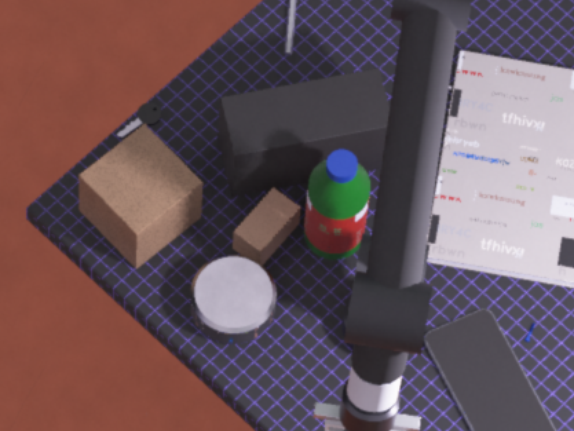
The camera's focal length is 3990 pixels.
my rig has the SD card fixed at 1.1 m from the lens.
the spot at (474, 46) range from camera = 4.1 m
